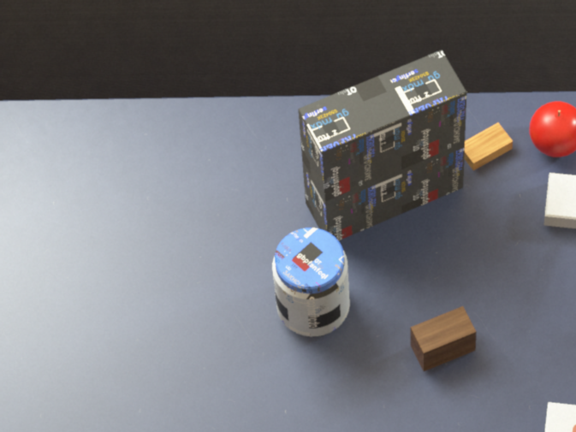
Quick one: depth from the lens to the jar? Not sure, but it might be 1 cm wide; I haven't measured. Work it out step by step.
True span ≈ 8.1 cm
Opposite edges: (274, 285), (348, 278)
Span in pixels = √((348 - 274)² + (285 - 278)²) = 74 px
Focal length ≈ 2390 px
Depth = focal length · true span / span in pixels = 2390 · 8.1 / 74 = 261.6 cm
